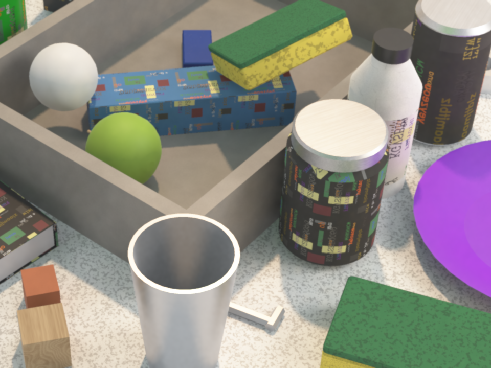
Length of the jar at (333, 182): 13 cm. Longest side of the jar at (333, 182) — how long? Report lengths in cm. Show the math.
Actual size = 13.0 cm, as given
So the length is 13.0 cm.
